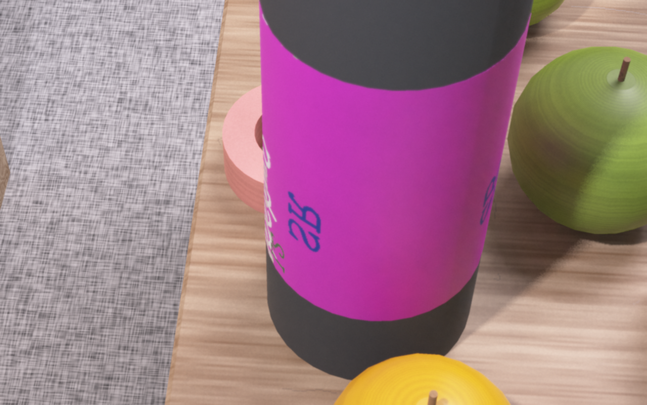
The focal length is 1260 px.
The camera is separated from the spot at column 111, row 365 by 1203 millimetres.
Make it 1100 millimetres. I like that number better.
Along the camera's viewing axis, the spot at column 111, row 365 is 1203 millimetres out.
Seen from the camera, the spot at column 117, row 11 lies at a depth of 1503 millimetres.
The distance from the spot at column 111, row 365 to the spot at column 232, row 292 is 764 millimetres.
